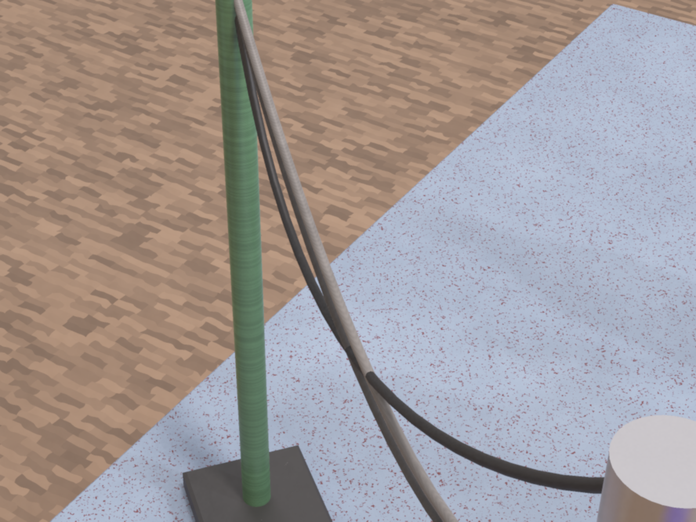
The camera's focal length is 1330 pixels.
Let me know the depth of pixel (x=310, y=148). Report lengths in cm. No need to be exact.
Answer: 278cm
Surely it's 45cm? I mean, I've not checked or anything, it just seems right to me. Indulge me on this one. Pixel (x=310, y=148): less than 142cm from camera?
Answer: no
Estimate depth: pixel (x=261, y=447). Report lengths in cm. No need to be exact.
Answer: 69cm
